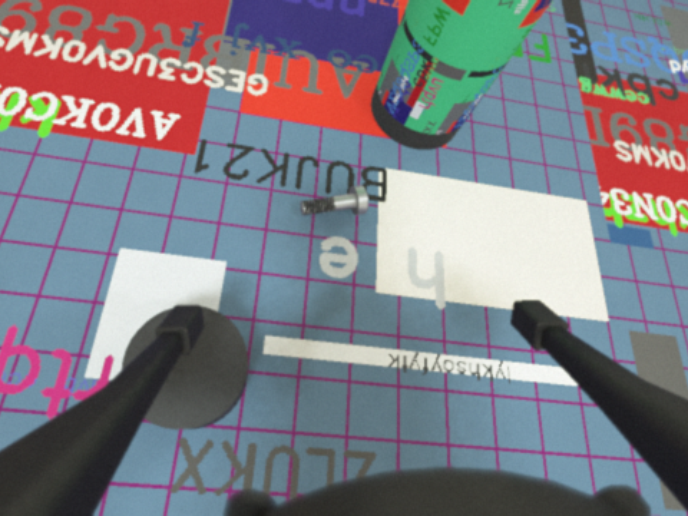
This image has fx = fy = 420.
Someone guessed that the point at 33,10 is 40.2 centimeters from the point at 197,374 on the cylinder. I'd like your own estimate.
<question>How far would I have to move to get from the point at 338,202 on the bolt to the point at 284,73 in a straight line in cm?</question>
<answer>9.7</answer>
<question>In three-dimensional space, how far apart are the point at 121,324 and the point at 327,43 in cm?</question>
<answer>20.7</answer>
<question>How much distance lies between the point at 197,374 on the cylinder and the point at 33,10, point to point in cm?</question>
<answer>23.5</answer>
